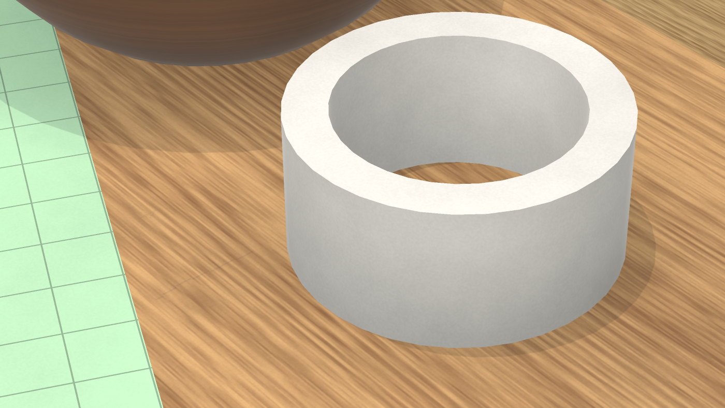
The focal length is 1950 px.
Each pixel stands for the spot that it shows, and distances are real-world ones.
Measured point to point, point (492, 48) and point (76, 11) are 133 millimetres apart.
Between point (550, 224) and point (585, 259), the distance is 24 millimetres.
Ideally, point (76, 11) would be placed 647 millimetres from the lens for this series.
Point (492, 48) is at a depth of 597 millimetres.
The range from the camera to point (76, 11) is 617 millimetres.
